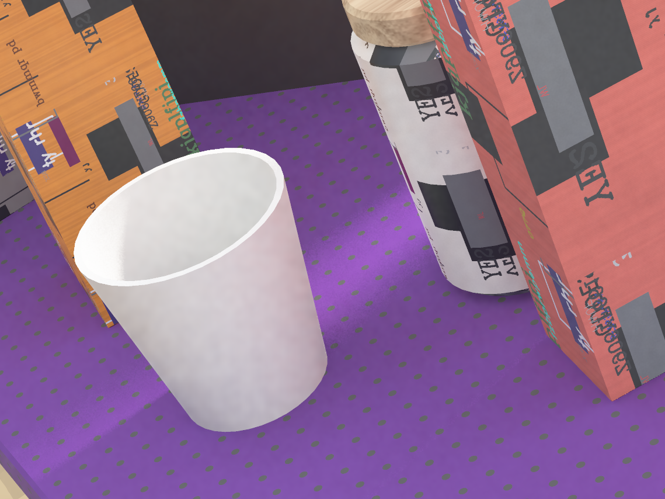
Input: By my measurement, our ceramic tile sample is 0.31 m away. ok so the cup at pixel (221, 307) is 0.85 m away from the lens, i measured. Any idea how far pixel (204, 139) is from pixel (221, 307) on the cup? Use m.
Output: ~0.258 m
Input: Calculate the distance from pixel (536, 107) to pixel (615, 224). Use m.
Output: ~0.058 m
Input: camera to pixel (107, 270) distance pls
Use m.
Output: ~0.893 m
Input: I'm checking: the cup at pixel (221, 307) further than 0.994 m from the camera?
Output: no
